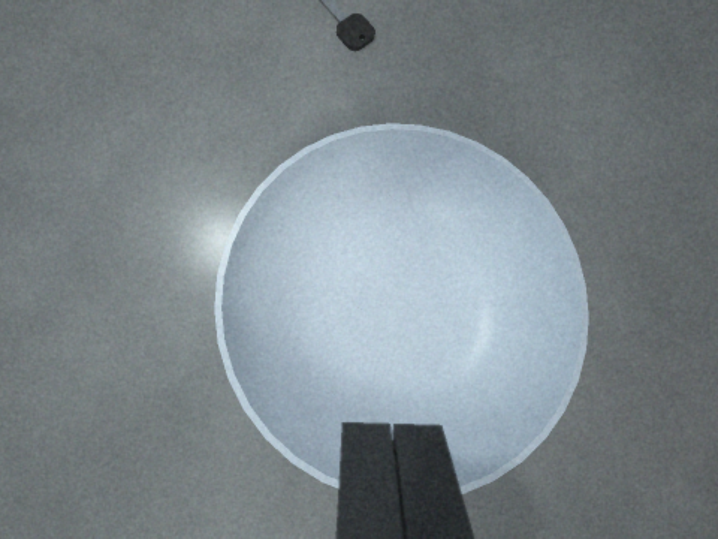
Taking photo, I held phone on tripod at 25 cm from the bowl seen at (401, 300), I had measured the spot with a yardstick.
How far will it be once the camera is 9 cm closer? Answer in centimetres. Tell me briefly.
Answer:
That comes to 16 cm.
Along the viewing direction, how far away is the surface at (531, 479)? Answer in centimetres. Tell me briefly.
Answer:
The z-distance from the camera to the surface at (531, 479) is 24.3 cm.
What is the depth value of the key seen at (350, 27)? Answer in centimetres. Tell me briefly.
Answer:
Seen from the camera, the key seen at (350, 27) lies at a depth of 28.3 cm.
